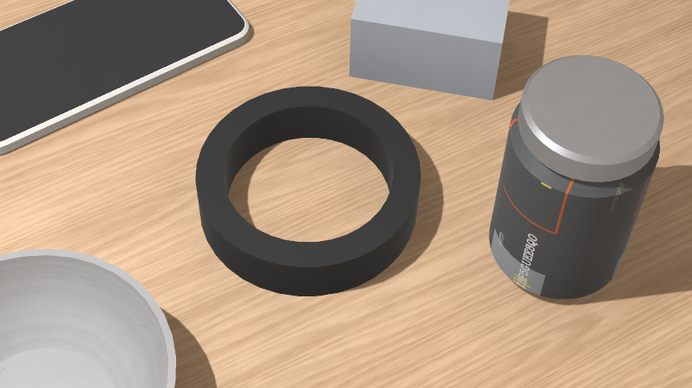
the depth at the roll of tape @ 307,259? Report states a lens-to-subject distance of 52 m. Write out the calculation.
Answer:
52 m can't be right, so I'll go by the picture.
Physical size ≈ 9.8 cm
Endpoints: (197, 191), (418, 191)
Apparent size = 418 - 197 = 221 px
Focal length ≈ 1170 px
Depth = focal length · physical size / apparent size = 1170 · 9.8 / 221 = 51.9 cm
